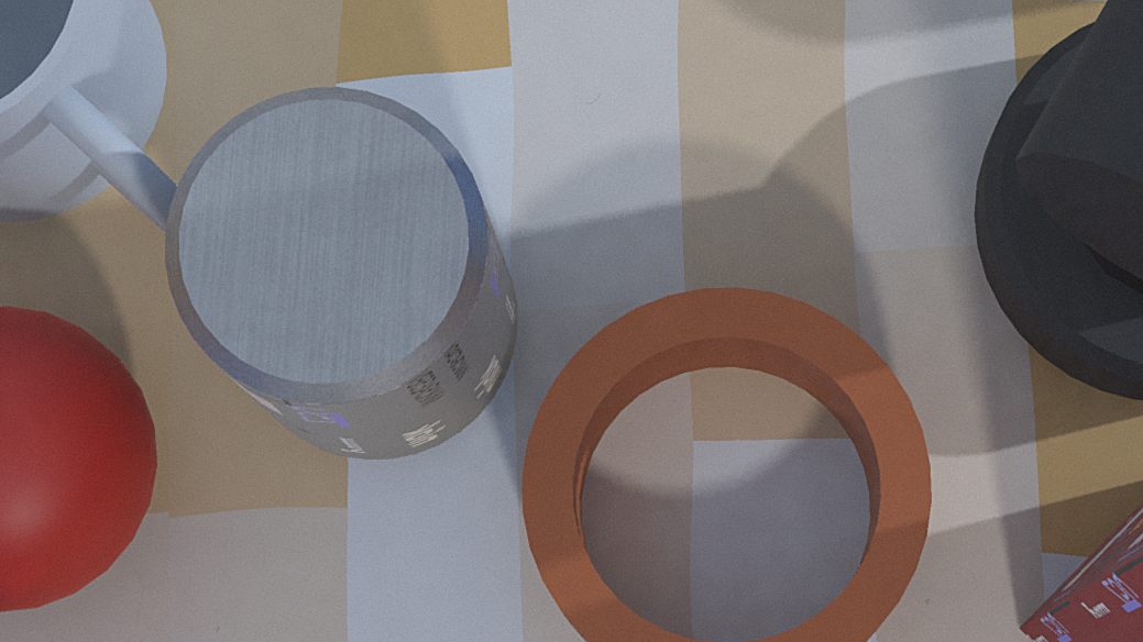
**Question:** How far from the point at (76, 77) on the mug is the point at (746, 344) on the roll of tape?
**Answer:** 0.177 m

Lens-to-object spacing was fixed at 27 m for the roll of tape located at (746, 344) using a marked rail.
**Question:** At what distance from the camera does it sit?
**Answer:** Roughly 0.709 m. The 27 m figure must have the wrong number or unit.

